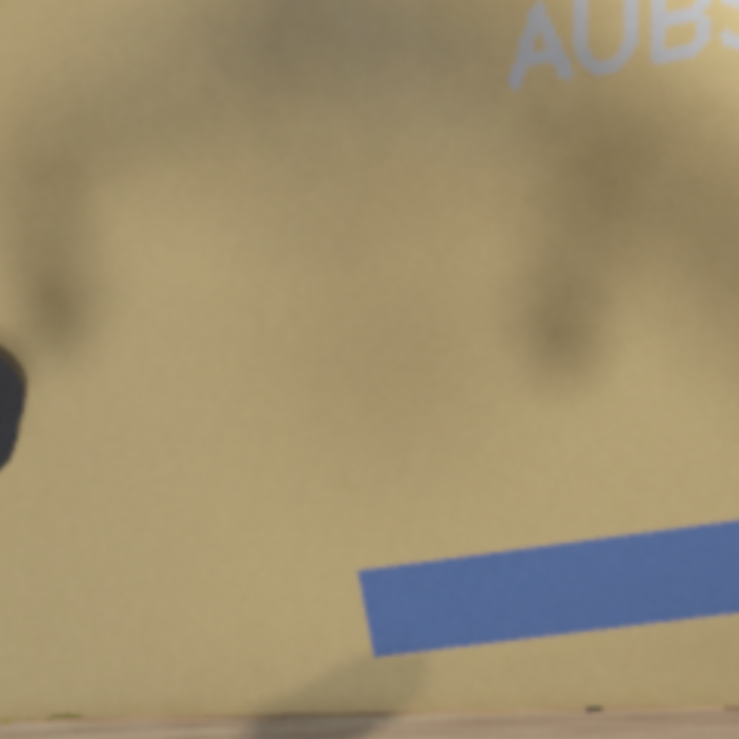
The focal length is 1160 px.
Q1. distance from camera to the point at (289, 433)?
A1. Looks like 183 mm.

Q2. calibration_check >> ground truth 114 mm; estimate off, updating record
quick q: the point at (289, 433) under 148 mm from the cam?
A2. yes

